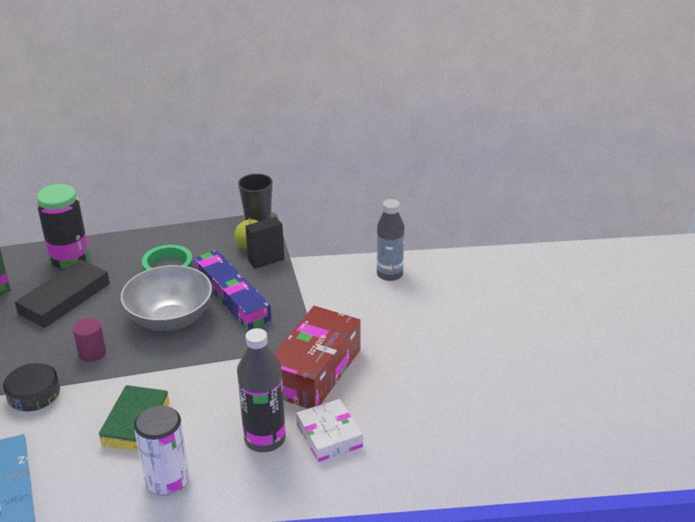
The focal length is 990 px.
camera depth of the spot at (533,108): 2.19 metres.
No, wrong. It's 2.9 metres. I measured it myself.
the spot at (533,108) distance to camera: 2.9 metres.
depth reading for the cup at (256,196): 2.56 metres.
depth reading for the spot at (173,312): 2.36 metres.
